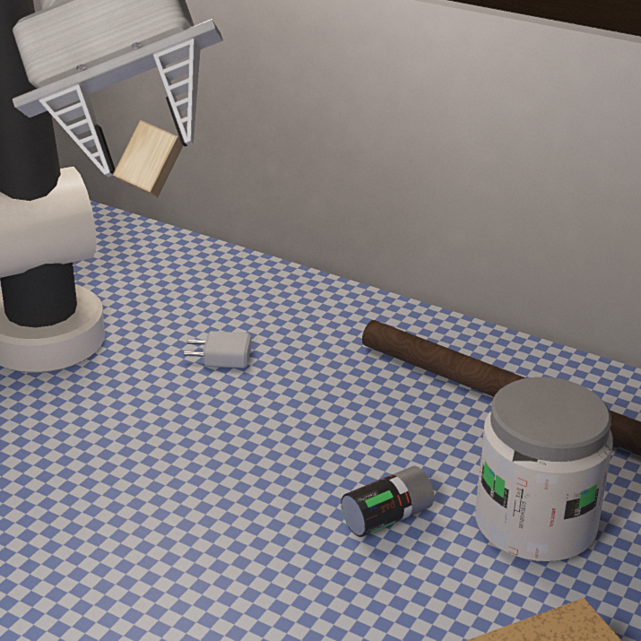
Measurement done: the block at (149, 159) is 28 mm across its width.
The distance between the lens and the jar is 801 mm.
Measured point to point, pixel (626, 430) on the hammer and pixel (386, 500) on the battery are 217 mm apart.
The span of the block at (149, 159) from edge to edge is 28 mm.
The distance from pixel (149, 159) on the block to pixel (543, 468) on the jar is 337 mm.
